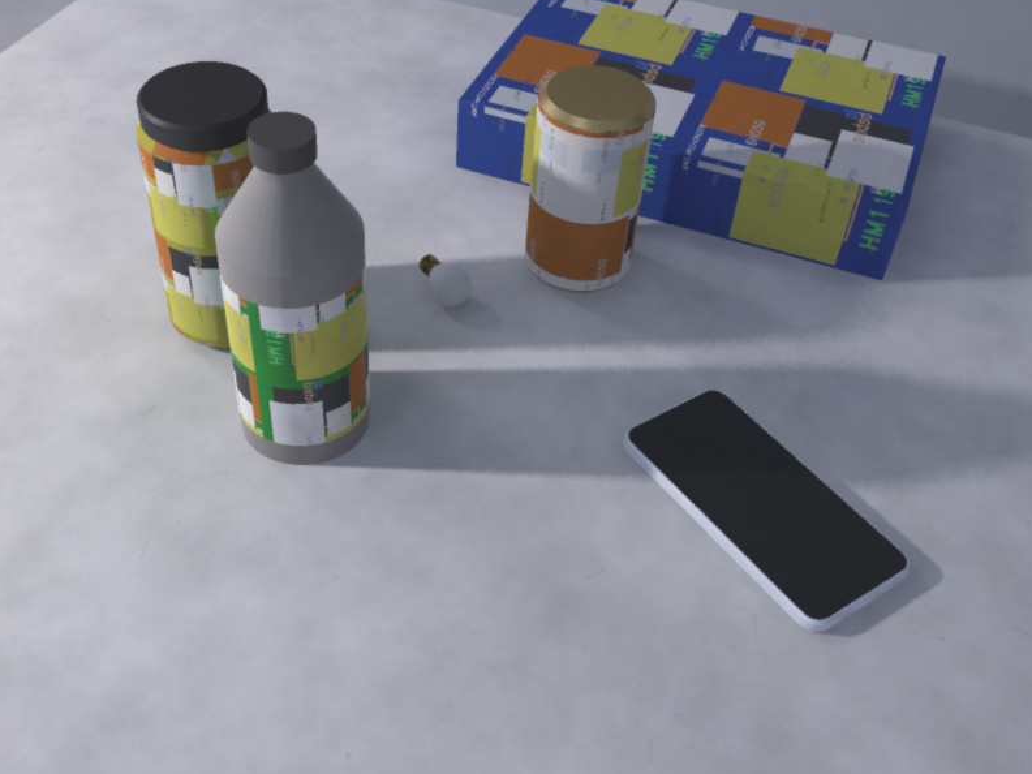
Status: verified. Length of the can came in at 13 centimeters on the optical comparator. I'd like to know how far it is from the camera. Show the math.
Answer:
Real size ≈ 13.0 cm (your figure)
Opposite edges: (576, 290), (601, 66)
Size in the image = √((601 − 576)² + (290 − 66)²) = 225 px
Focal length ≈ 1210 px
Distance from the camera = focal length × real size ÷ size in the image = 1210 × 13.0 ÷ 225 = 69.9 cm
